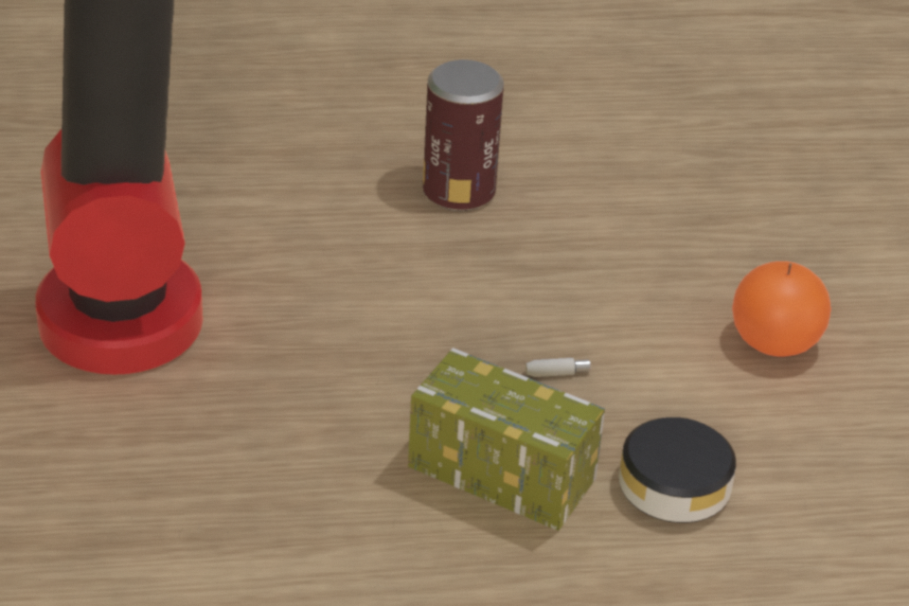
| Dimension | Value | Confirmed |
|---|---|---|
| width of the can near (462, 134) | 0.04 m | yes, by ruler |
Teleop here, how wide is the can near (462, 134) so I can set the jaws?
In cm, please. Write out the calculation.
Physical size ≈ 4.0 cm (from the question)
So the width is 4.0 cm.
